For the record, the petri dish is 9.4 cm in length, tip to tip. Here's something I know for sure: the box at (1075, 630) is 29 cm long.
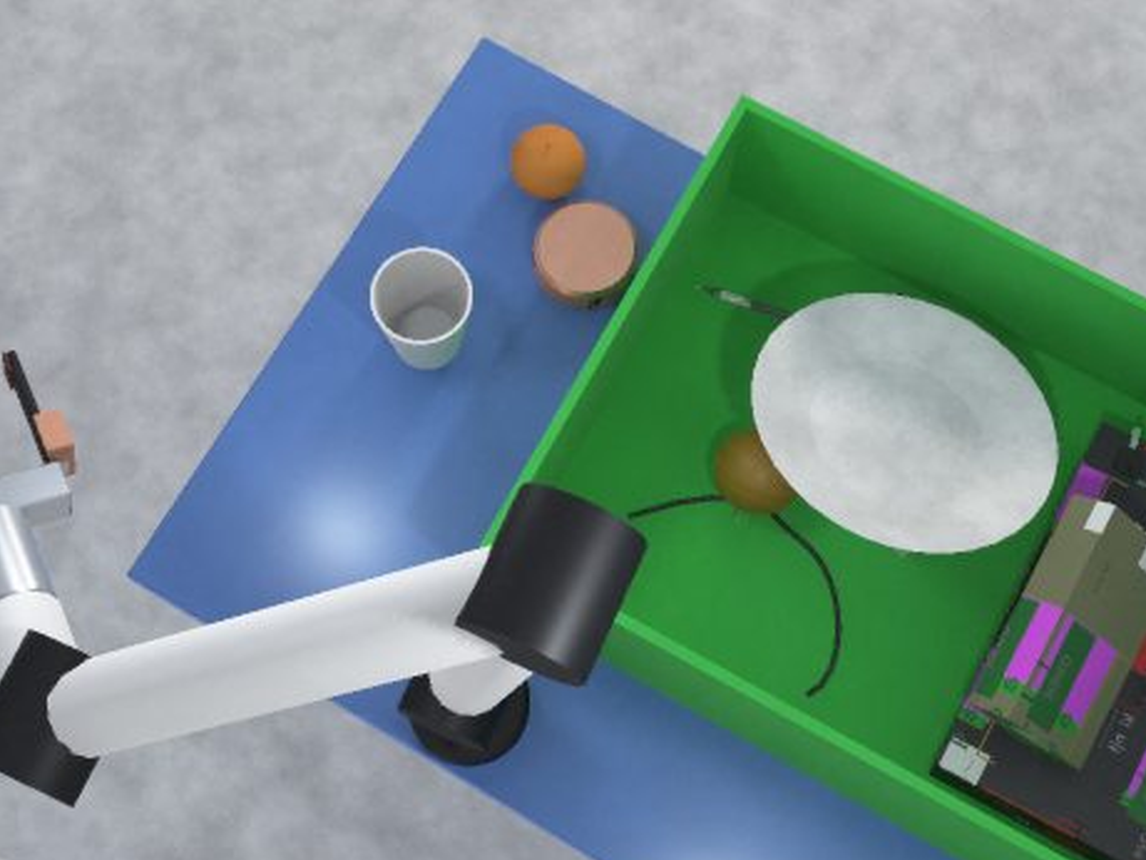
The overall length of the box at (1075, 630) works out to 29 cm.
